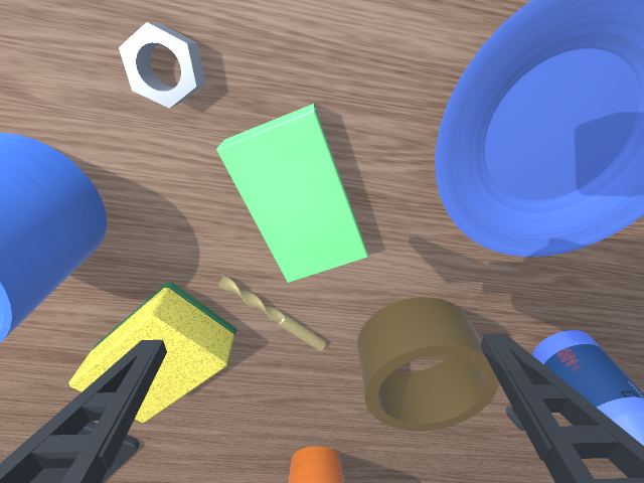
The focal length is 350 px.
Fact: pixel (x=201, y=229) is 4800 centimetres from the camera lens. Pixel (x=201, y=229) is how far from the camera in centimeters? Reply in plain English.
About 23 centimetres, going by the photo. Is 4800 centimetres a typo?

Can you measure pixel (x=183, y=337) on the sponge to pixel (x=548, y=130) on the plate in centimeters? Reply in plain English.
Around 25.8 centimetres.

